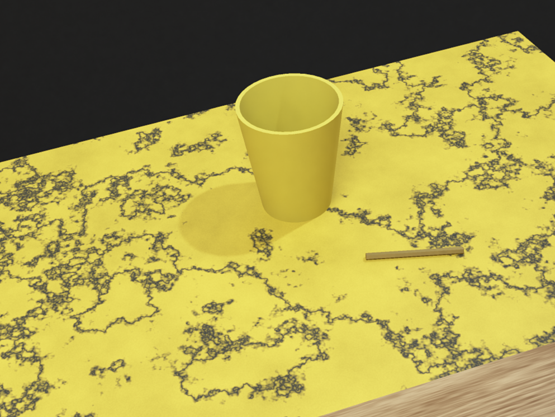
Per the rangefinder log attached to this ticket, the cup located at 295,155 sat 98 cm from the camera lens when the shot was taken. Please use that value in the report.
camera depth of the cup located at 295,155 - 98 cm
